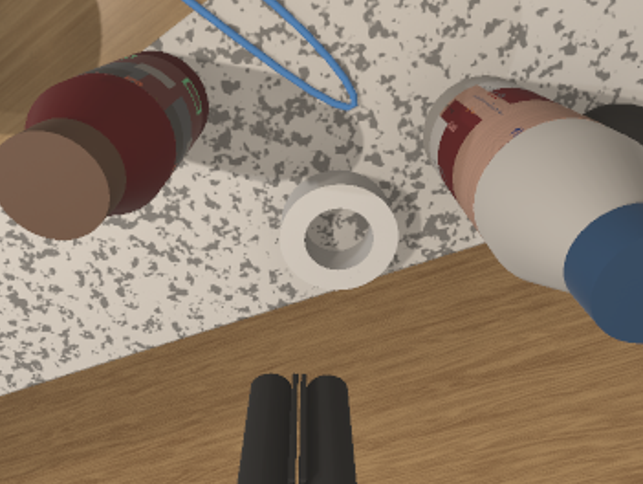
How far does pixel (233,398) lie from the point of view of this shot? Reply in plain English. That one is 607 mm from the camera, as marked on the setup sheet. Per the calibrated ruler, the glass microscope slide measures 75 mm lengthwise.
The camera sees pixel (233,398) at a depth of 607 mm.
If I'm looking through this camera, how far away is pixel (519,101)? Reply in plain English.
The z-distance from the camera to pixel (519,101) is 143 mm.
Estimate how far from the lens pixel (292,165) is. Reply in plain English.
Measured from the camera, pixel (292,165) is 195 mm away.
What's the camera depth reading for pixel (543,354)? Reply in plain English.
Pixel (543,354) is at a depth of 503 mm.
